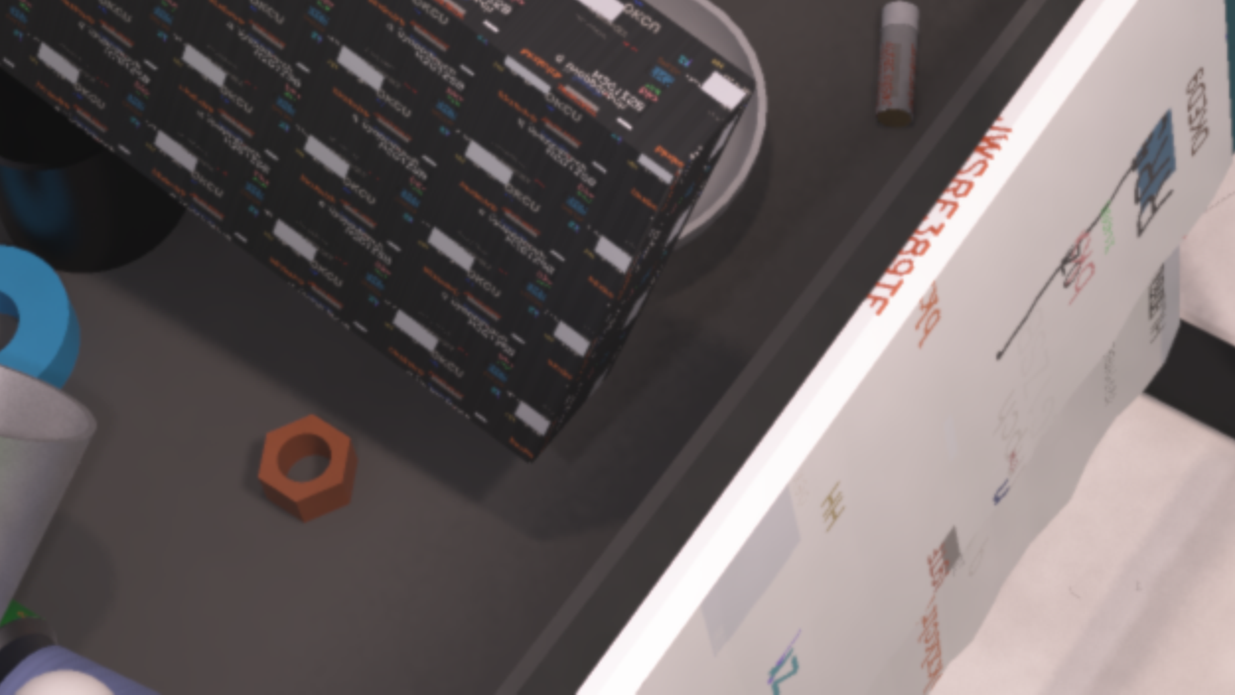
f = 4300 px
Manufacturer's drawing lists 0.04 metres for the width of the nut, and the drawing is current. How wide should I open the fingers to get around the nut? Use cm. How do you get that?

Real size = 4.0 cm, as given
No estimate is needed, so the answer is 4.0 cm.
